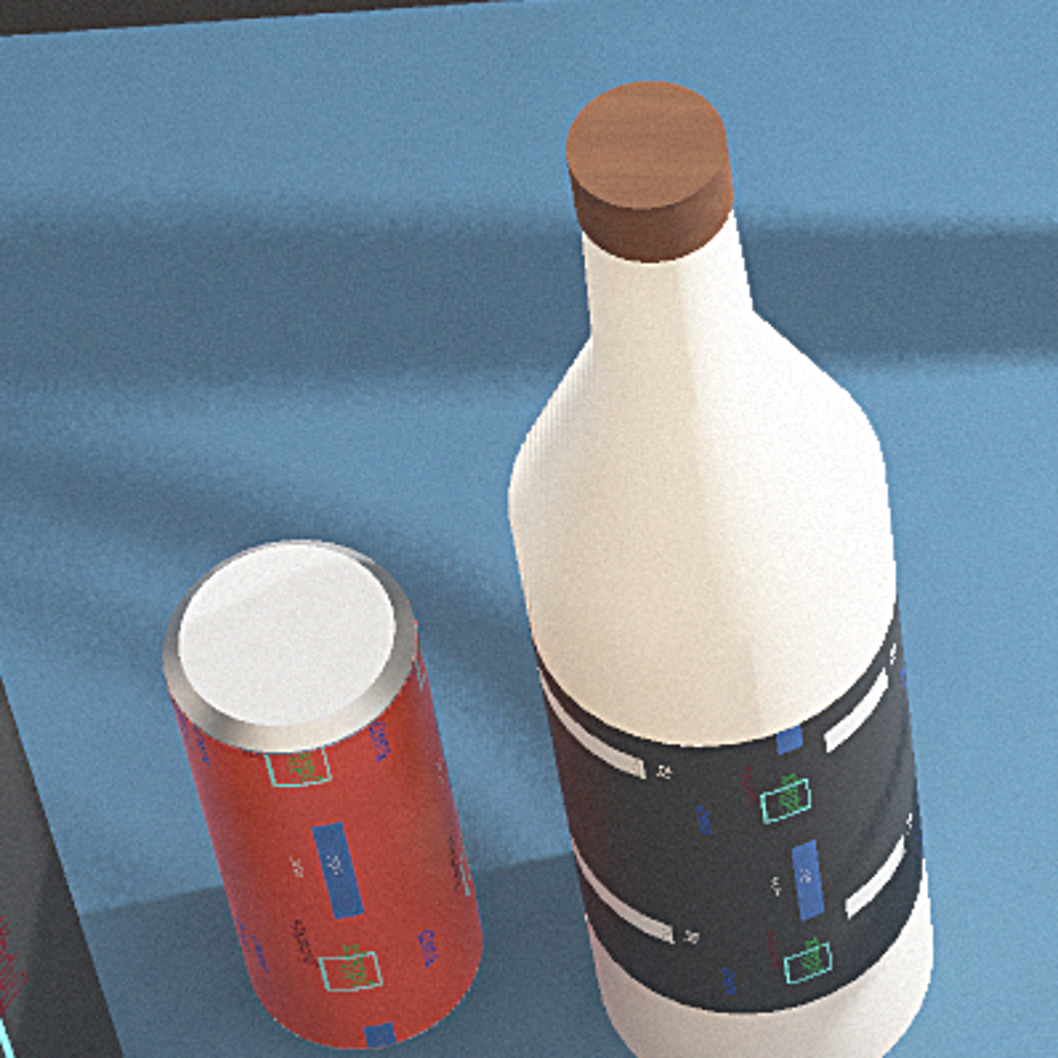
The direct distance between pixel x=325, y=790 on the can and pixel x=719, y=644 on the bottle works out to 0.12 m.
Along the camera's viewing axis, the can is 1.32 m out.
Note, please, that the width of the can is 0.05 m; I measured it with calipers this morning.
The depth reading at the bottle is 1.2 m.
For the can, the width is 0.05 m.
